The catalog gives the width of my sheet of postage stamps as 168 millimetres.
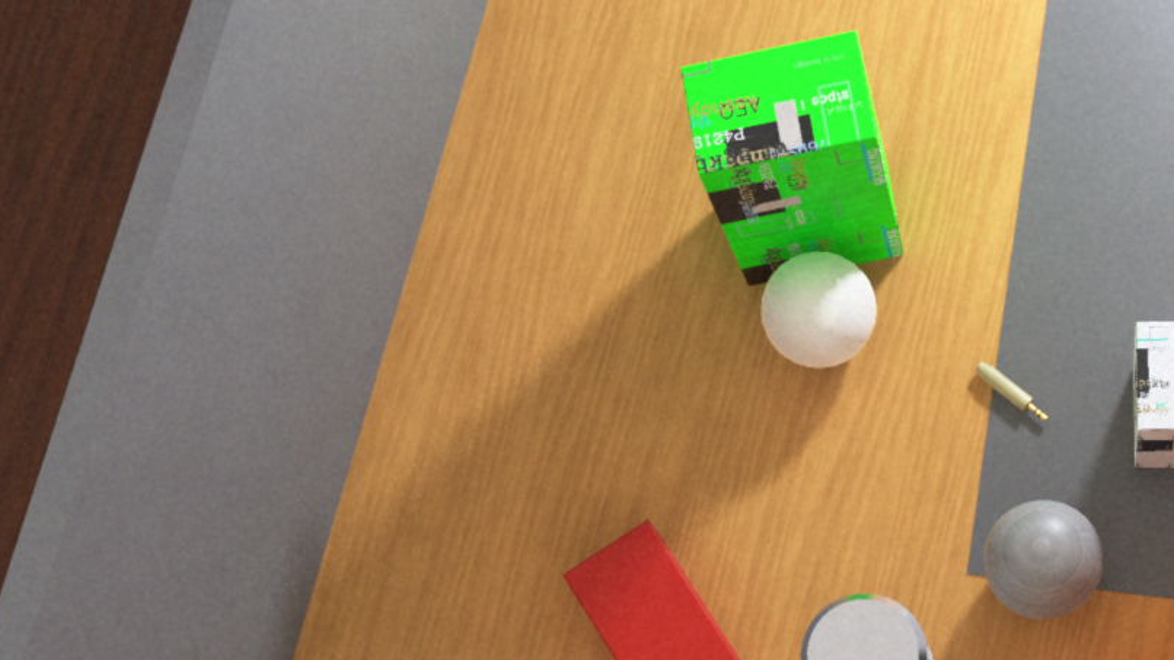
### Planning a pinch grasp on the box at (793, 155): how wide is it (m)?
0.096

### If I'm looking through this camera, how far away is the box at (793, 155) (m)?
1.134

